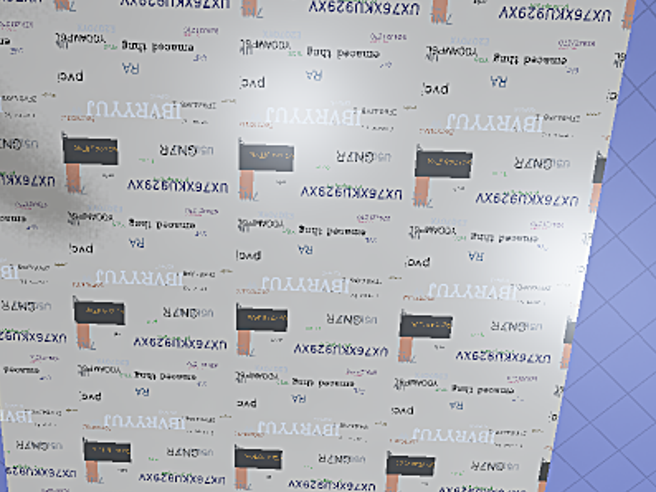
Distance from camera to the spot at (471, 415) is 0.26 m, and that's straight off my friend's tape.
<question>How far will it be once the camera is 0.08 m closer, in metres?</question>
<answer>0.18</answer>
